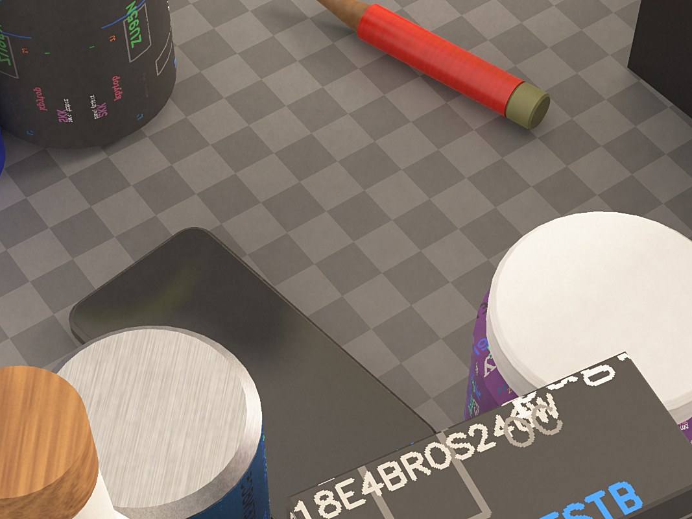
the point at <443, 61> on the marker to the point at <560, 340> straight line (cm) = 25.3
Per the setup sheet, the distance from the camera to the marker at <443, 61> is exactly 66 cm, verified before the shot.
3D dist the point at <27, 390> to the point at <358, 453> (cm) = 25.9
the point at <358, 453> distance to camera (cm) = 55.2
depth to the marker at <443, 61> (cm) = 66
